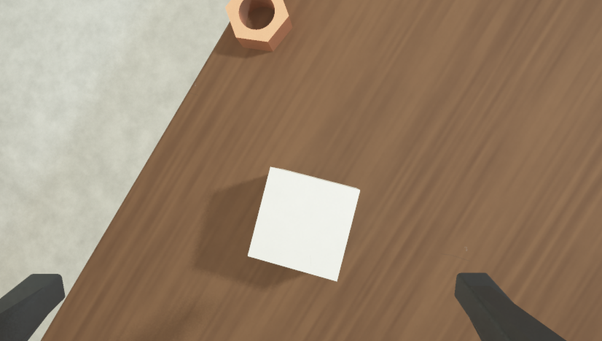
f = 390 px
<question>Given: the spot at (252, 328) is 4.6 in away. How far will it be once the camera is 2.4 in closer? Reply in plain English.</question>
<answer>Going by the figure you gave, it's 2.2 in.</answer>
